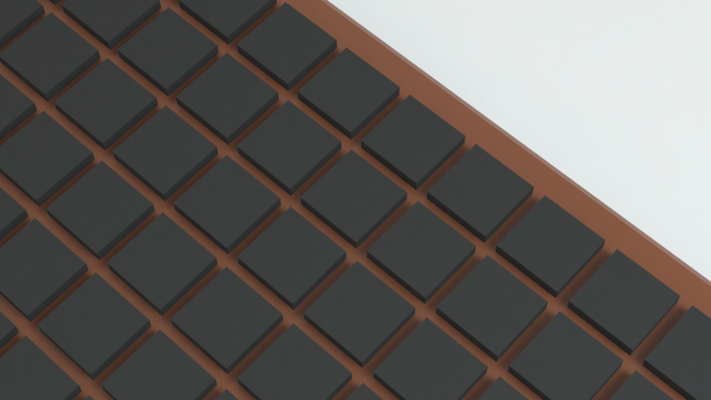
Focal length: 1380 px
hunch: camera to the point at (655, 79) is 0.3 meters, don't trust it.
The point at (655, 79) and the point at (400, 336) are 0.096 meters apart.
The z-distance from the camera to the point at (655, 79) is 0.326 meters.
